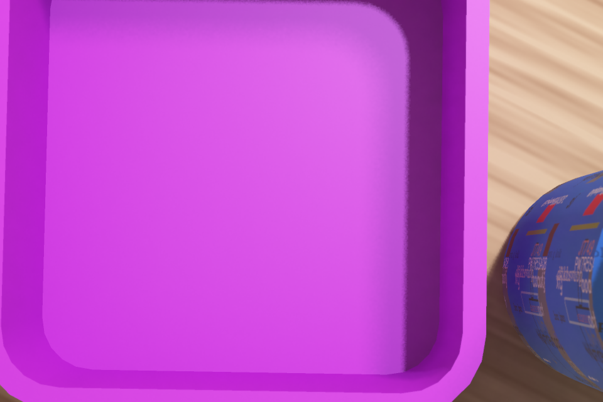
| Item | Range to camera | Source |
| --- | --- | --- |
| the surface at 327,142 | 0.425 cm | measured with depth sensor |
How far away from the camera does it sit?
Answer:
Roughly 0.425 m. The 0.425 cm figure must have the wrong number or unit.
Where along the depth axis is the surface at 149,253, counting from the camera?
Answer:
0.423 m
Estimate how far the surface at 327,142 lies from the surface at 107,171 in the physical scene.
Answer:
0.072 m
